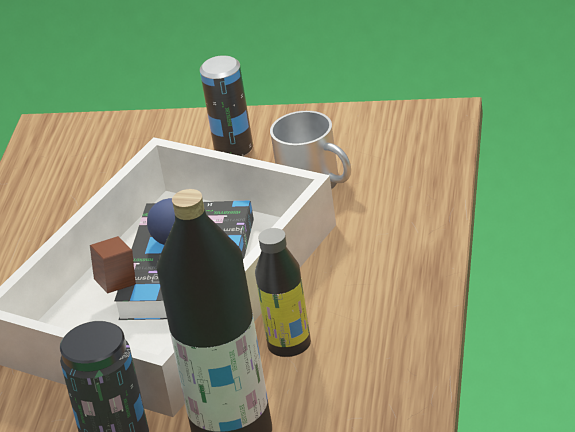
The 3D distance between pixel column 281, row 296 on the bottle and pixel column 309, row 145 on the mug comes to 0.3 m.
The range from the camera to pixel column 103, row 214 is 2.2 m.
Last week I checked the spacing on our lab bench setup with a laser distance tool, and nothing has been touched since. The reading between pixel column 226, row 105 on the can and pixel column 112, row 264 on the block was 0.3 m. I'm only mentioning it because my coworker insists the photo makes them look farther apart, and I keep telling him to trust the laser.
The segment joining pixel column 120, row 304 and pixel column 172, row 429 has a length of 0.2 m.
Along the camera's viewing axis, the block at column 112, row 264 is 1.9 m out.
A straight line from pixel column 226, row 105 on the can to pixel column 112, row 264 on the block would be 0.3 m long.
